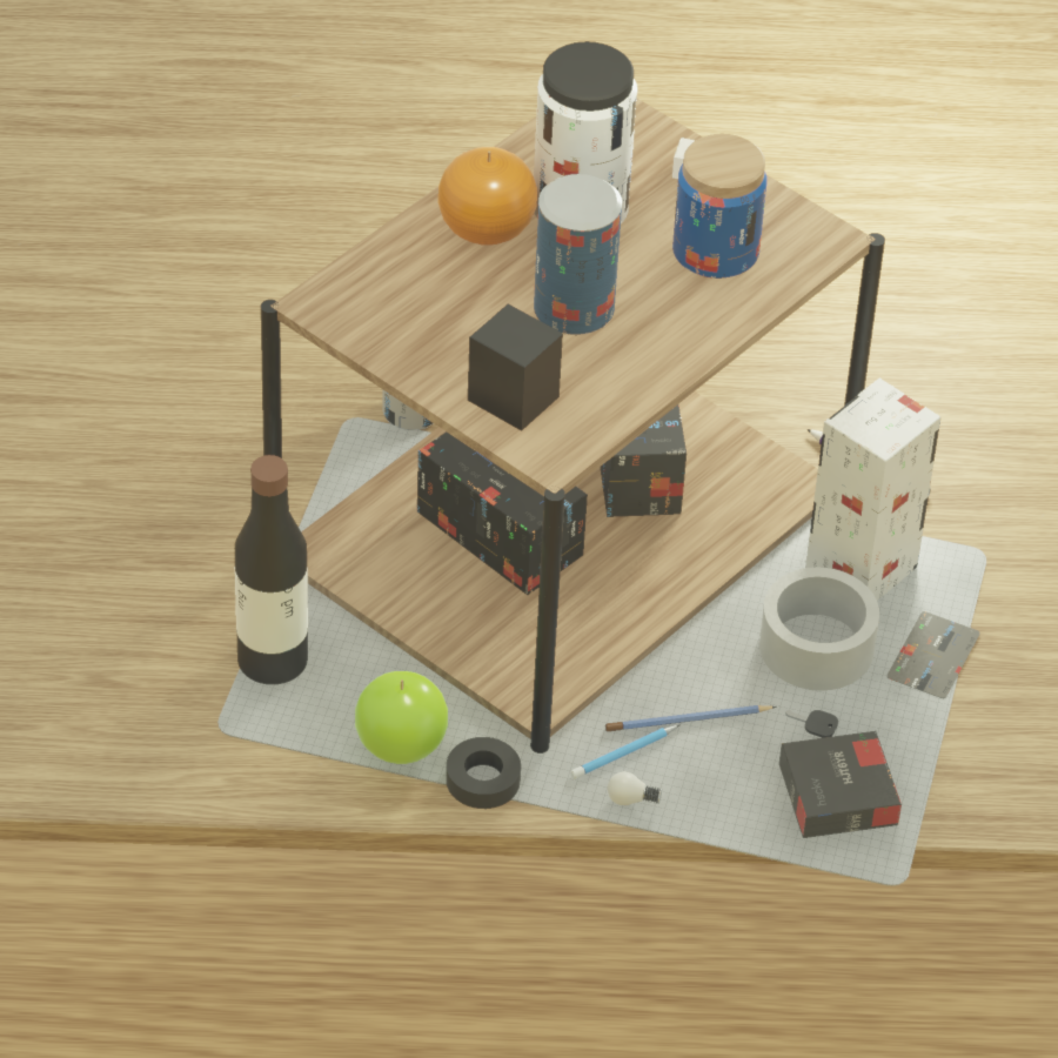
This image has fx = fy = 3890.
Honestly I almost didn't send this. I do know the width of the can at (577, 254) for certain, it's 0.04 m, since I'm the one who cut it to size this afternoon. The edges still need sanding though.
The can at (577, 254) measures 0.04 m across.
